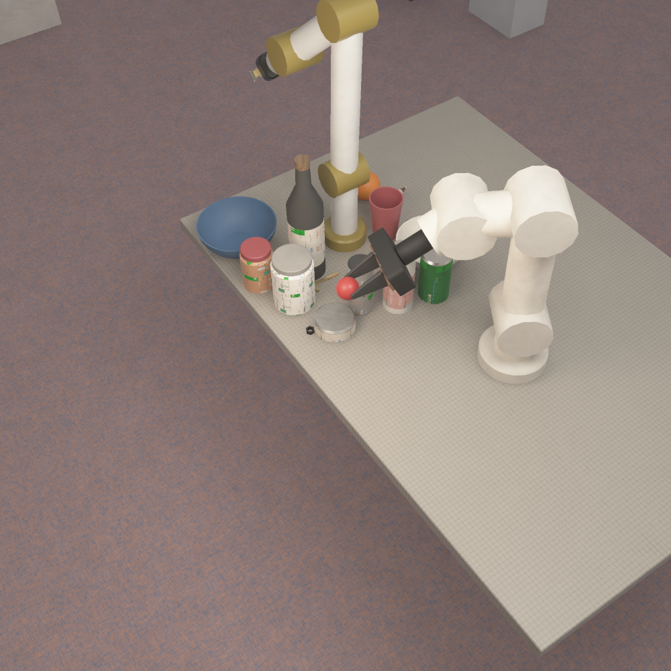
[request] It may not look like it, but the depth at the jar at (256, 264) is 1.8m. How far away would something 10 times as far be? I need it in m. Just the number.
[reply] 18
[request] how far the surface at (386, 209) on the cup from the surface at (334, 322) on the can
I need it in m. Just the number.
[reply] 0.28
